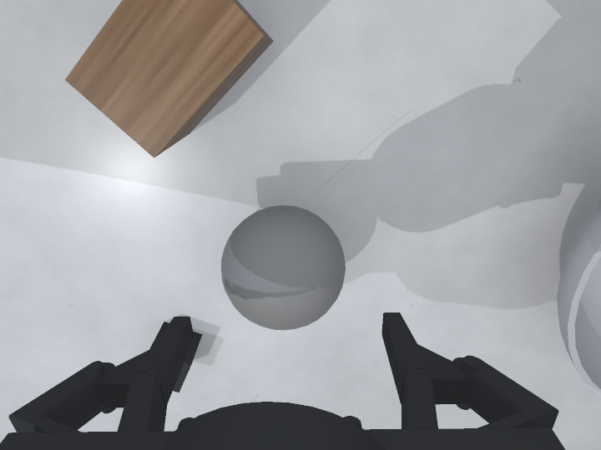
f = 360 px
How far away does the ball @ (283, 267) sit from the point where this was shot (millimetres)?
~139mm

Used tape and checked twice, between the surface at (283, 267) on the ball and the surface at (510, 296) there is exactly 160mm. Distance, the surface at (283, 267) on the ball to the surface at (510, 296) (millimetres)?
160mm

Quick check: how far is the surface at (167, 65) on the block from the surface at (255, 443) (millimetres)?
~120mm

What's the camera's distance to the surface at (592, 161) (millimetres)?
~190mm

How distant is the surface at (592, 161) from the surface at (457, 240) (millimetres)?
~78mm

